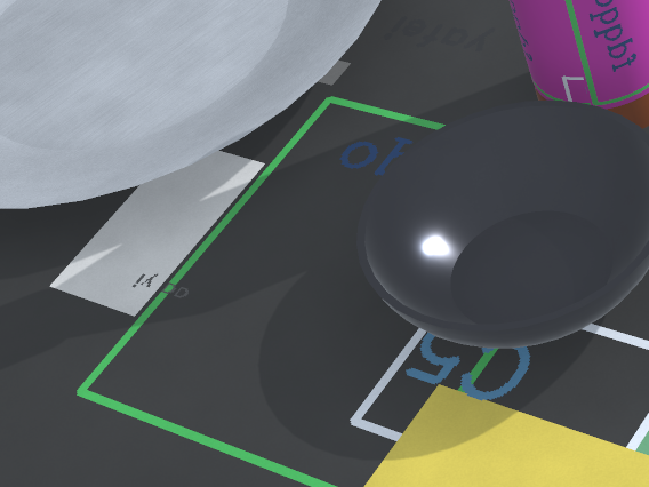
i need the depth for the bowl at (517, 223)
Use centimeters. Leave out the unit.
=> 76.3
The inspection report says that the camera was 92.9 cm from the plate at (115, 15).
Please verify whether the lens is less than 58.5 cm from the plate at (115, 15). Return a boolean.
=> False
